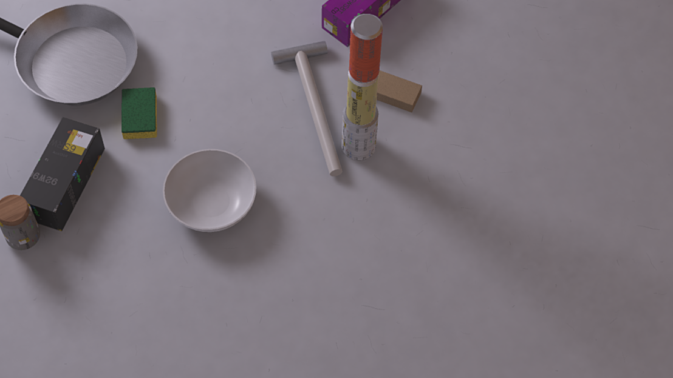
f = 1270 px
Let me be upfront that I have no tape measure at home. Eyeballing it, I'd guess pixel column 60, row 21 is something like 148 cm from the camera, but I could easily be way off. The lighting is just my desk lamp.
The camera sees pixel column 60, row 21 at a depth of 256 cm.
